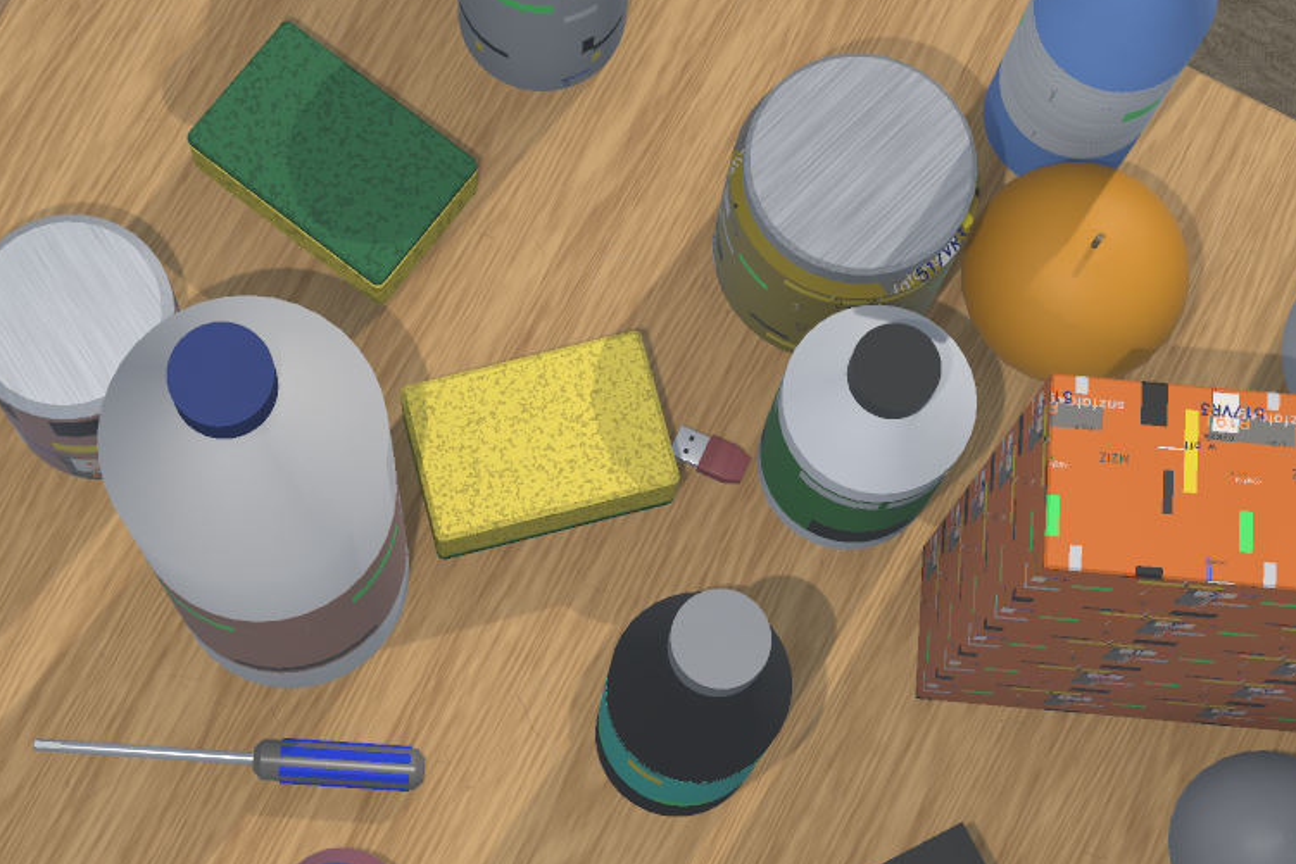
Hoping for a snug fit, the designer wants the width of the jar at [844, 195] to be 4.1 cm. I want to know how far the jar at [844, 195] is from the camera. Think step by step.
Real size: about 8.6 cm
Edges: (728, 178), (966, 235)
Apparent size = sqrt((966 - 728)^2 + (235 - 178)^2) = 245 px
Focal length: about 3030 px
Depth = focal length * real size / apparent size = 3030 * 8.6 / 245 = 106.4 cm
